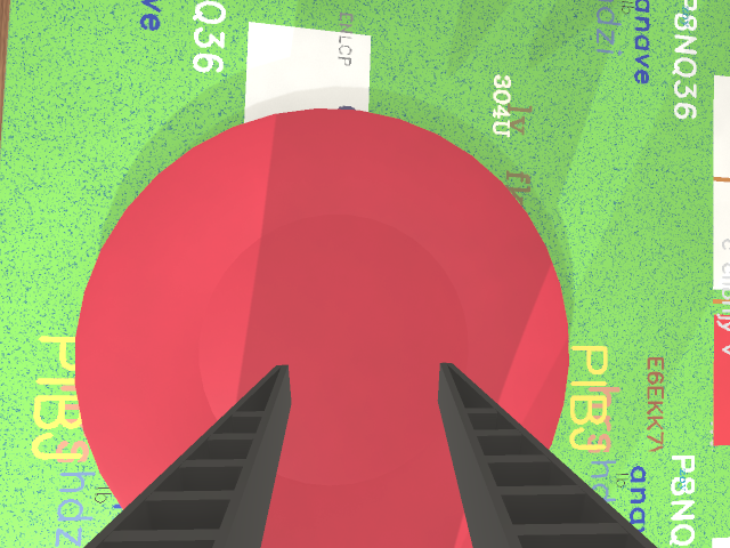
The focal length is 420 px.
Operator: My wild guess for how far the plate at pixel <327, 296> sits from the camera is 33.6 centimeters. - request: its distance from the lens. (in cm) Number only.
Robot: 24
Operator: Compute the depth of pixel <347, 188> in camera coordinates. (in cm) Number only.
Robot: 24
